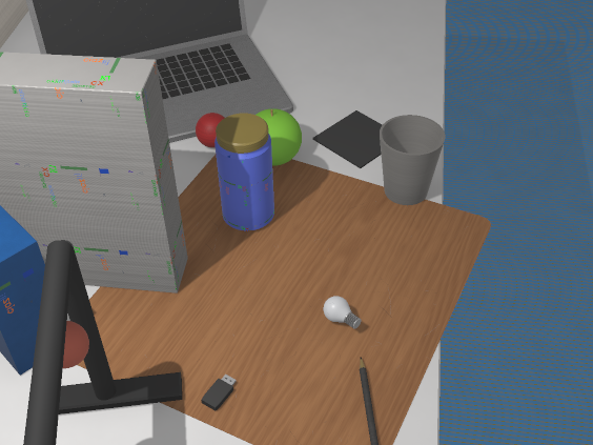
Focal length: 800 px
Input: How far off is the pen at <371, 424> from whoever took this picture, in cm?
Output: Roughly 81.3 cm.
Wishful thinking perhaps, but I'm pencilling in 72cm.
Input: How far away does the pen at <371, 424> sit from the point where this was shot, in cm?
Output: 81.3 cm, roughly.
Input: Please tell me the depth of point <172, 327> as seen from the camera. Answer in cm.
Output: About 91.4 cm from the camera.
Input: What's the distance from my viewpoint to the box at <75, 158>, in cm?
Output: Somewhere near 81.7 cm.
